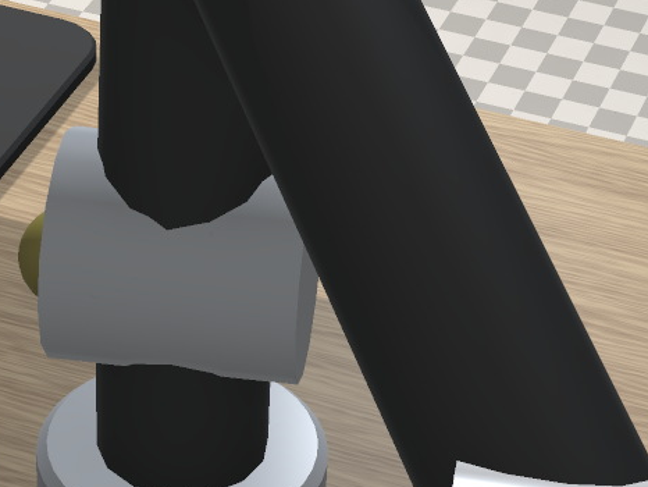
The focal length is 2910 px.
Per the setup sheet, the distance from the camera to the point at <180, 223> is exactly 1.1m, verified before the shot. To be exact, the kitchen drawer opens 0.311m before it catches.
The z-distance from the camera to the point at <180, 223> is 1.1m.
